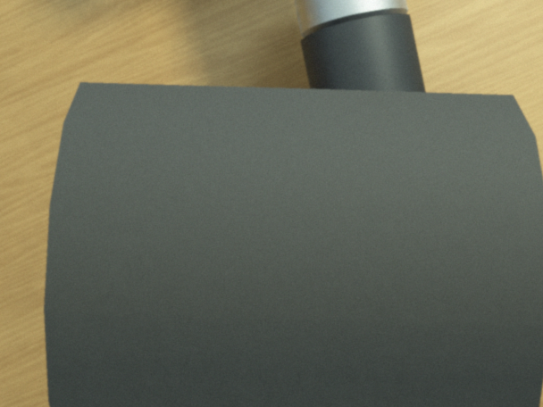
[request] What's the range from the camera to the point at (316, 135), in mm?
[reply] 155 mm
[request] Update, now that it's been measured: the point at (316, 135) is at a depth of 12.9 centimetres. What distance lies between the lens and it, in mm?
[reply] 129 mm
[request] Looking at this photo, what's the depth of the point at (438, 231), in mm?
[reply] 122 mm
